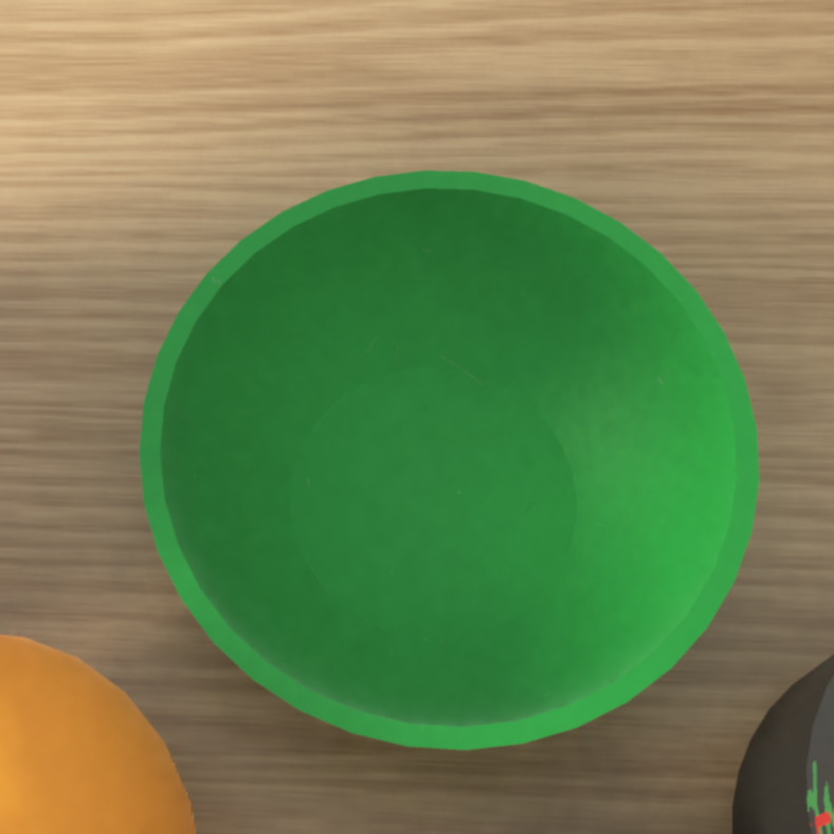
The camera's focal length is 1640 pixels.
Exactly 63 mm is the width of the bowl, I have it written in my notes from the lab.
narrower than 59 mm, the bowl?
No

